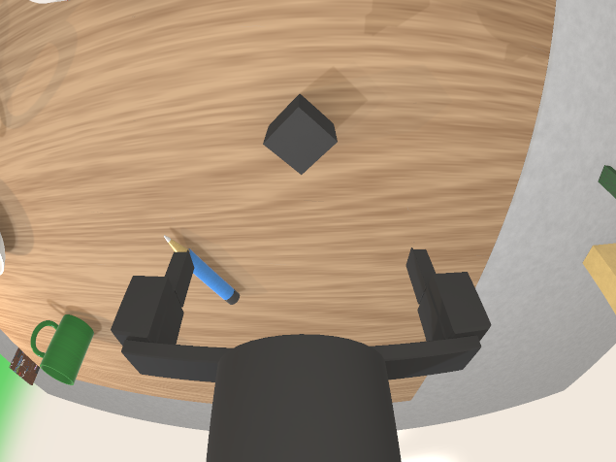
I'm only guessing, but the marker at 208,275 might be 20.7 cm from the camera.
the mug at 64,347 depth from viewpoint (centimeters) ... 38.6
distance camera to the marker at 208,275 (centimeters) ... 33.3
